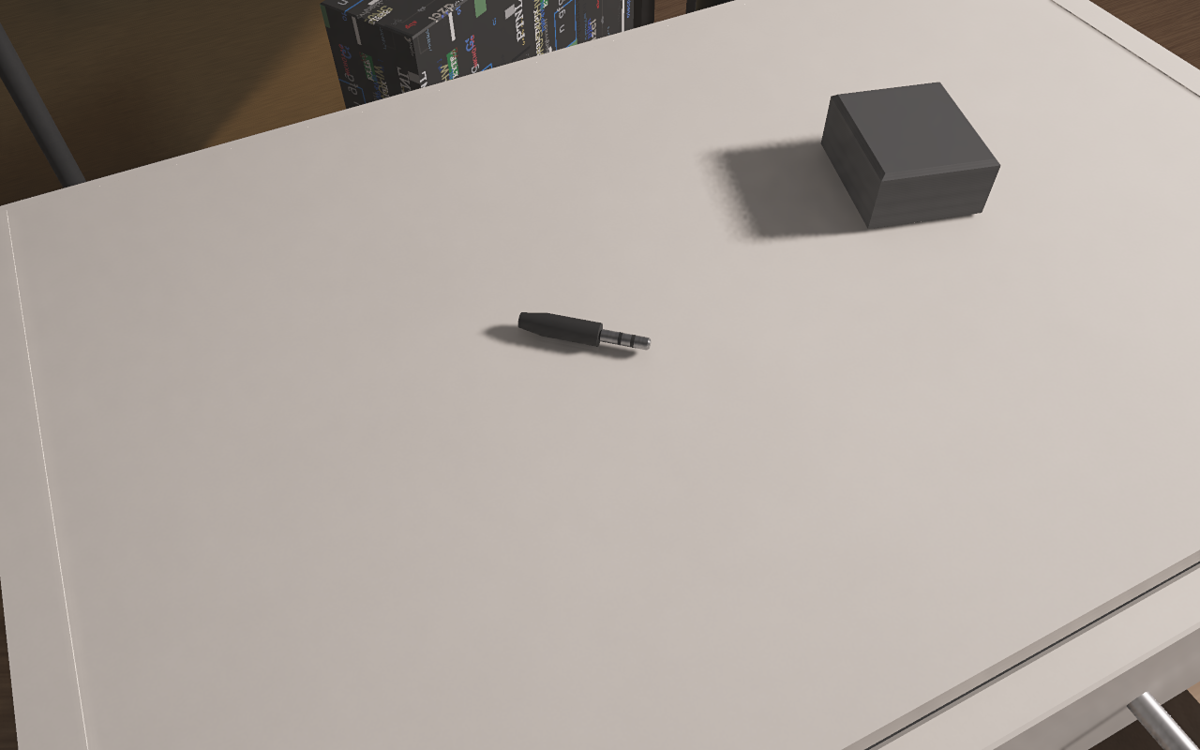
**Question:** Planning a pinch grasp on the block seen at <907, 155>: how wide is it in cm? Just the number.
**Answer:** 4.4

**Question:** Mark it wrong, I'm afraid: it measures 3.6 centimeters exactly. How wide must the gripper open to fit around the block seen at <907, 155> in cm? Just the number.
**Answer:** 3.6

